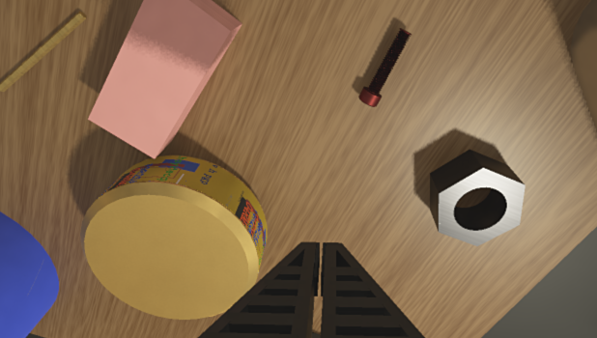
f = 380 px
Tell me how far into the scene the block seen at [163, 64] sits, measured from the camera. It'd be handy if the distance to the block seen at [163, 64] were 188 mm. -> Approximately 155 mm.
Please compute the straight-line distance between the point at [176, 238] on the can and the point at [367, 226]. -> Approximately 98 mm.
